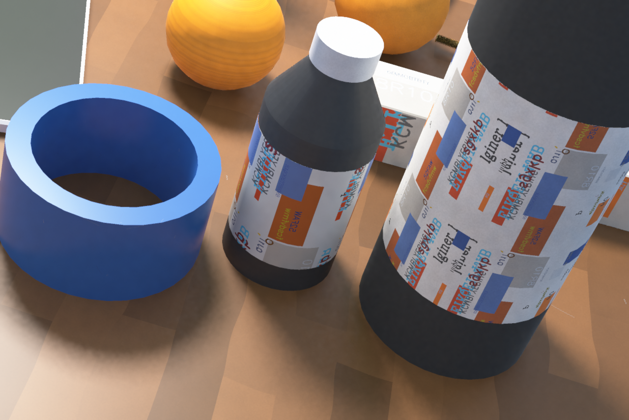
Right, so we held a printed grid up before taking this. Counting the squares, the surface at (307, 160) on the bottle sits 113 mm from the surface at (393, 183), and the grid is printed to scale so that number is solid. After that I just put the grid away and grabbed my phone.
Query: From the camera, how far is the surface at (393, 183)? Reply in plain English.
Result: Relative to the camera, the surface at (393, 183) sits at a depth of 502 mm.
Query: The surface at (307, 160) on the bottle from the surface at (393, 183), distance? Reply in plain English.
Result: As the crow flies, the surface at (307, 160) on the bottle to the surface at (393, 183) is 113 mm.
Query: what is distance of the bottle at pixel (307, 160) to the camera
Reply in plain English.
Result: Seen from the camera, the bottle at pixel (307, 160) lies at a depth of 395 mm.
